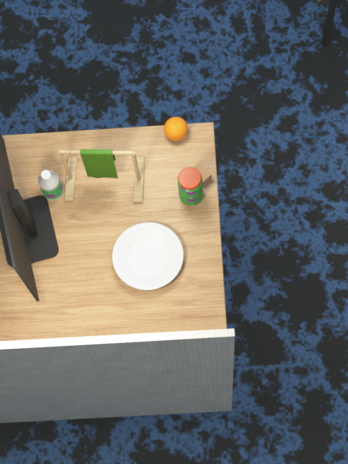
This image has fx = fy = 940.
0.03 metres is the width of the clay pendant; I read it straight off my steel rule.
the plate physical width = 0.22 metres
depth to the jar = 2.91 metres
